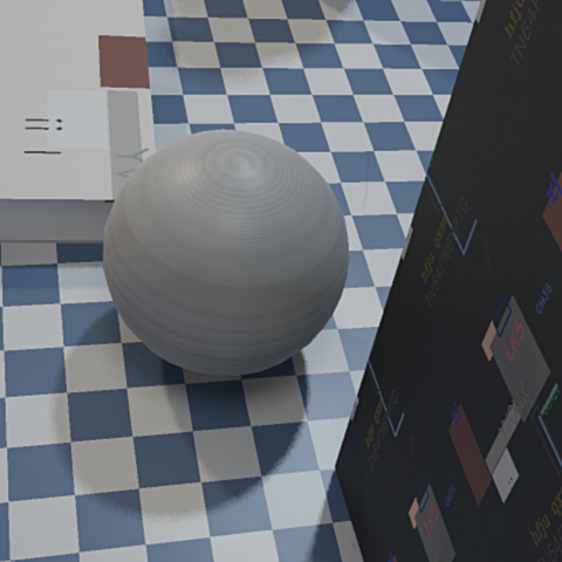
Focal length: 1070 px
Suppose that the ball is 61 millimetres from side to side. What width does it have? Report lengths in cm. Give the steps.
Real span = 6.1 cm (your figure)
There's nothing to calculate: the width is 6.1 cm.
